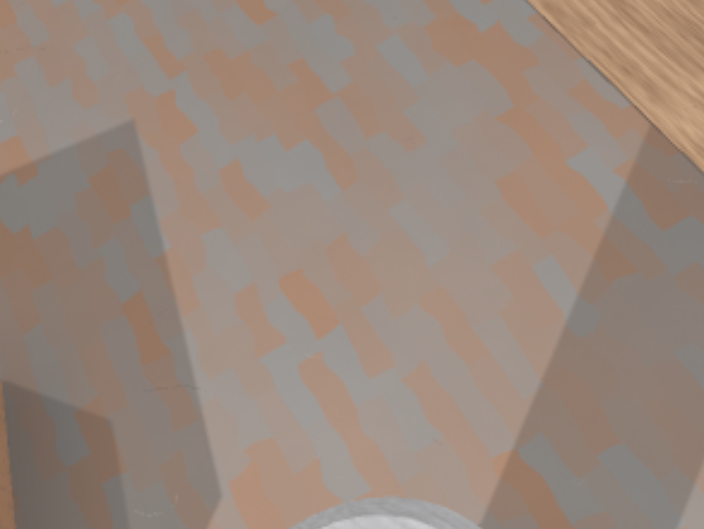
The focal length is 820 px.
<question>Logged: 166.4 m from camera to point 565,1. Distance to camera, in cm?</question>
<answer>Roughly 166.4 centimeters. The 166.4 m figure must have the wrong number or unit.</answer>
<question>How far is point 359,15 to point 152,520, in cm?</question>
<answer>~23.7 centimeters.</answer>
